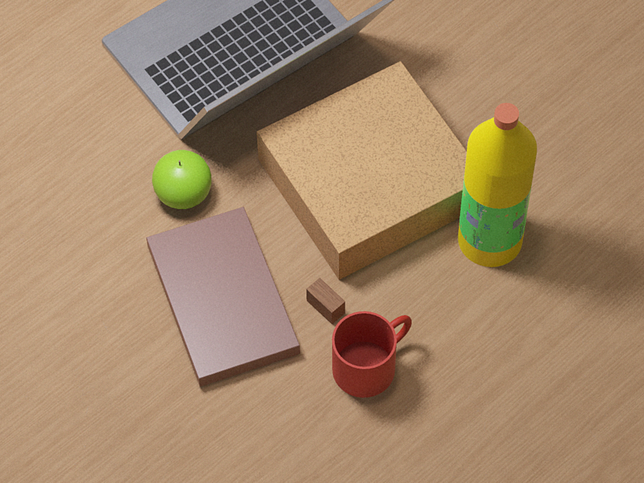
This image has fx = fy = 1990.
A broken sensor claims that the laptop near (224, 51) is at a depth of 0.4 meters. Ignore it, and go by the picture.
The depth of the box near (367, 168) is 2.7 meters.
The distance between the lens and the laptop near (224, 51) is 2.9 meters.
